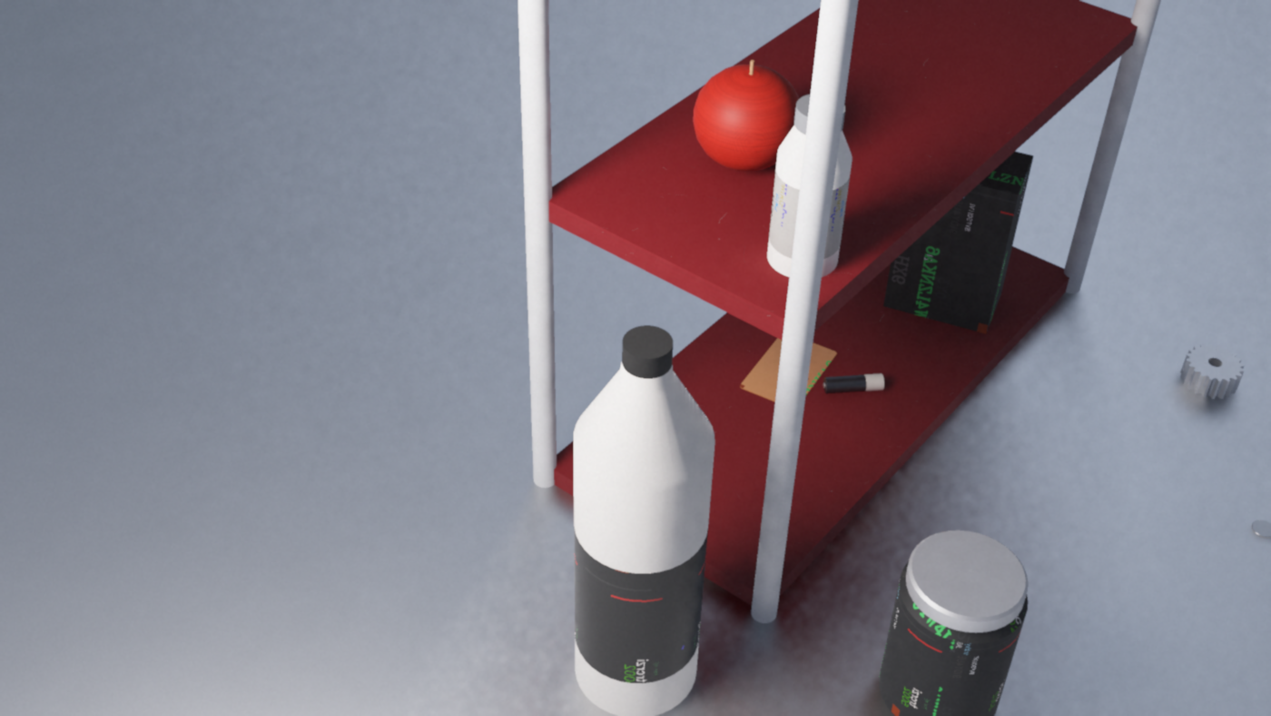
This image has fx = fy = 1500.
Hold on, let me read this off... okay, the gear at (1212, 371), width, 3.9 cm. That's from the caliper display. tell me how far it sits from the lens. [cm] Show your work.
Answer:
Real size = 3.9 cm (from the question)
Endpoints: (1184, 361), (1239, 381)
Size in pixels = sqrt((1239 - 1184)**2 + (381 - 361)**2) = 59 px
Depth = focal length * real size / size in pixels = 1500 * 3.9 / 59 = 99.2 cm
